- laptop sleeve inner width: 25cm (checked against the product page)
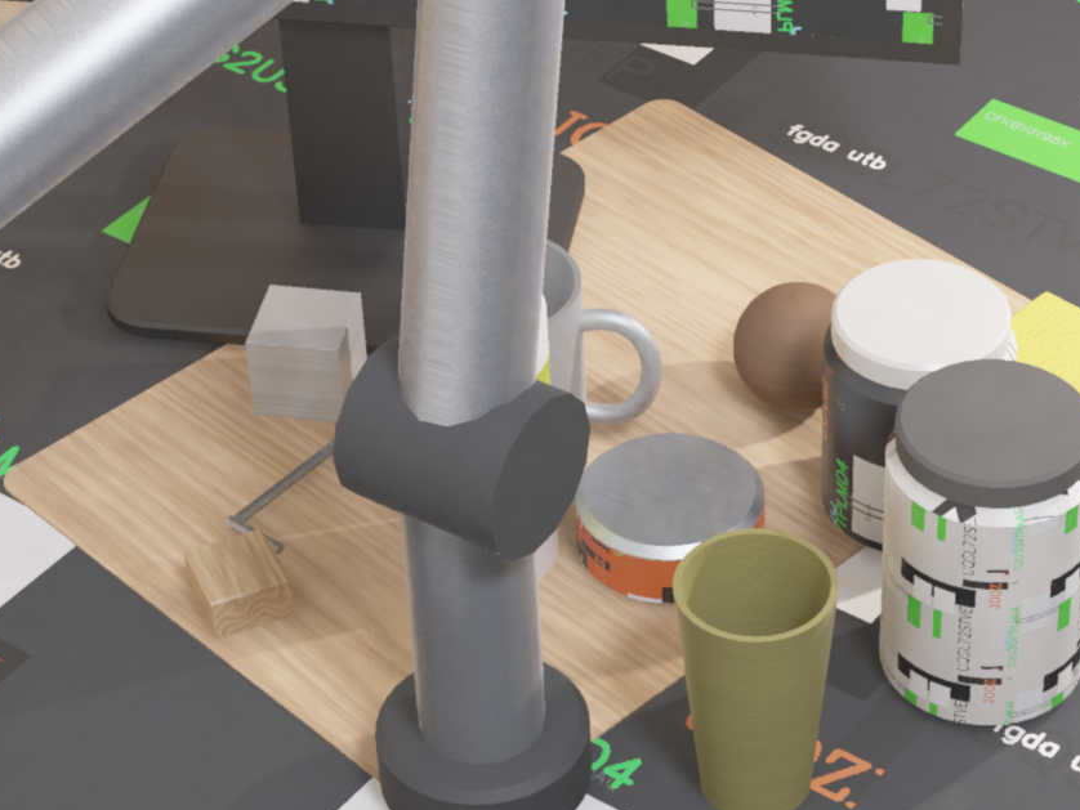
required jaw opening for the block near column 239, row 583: 4cm.
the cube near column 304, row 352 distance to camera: 156cm.
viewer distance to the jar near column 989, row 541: 135cm.
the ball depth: 154cm.
